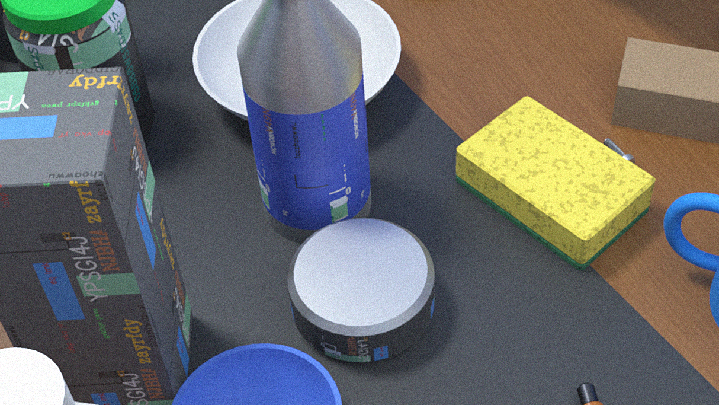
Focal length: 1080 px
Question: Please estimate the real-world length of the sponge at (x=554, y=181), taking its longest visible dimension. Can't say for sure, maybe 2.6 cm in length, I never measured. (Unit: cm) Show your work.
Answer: Depth ≈ 68.9 cm
Edge pixels: (483, 127), (626, 231)
Apparent size = √((626 - 483)² + (231 - 127)²) = 177 px
Physical size = depth · apparent size / focal length = 68.9 · 177 / 1080 = 11.3 cm
